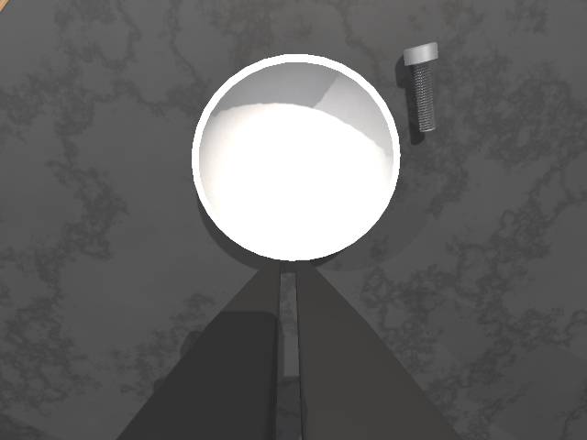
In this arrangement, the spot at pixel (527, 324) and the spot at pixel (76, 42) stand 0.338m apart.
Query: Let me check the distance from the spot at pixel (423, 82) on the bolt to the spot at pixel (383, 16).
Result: roughly 0.039m
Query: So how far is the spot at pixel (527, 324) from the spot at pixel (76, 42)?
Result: 0.338m
